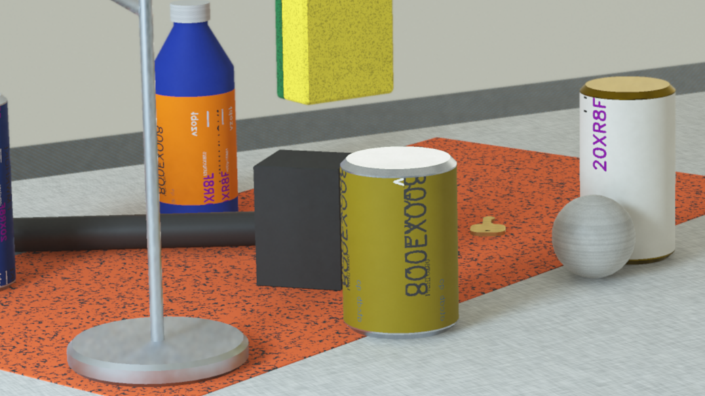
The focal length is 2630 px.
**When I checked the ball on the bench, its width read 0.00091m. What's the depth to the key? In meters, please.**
1.93m

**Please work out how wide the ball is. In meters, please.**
Roughly 0.06m. The 0.00091m figure must have the wrong number or unit.

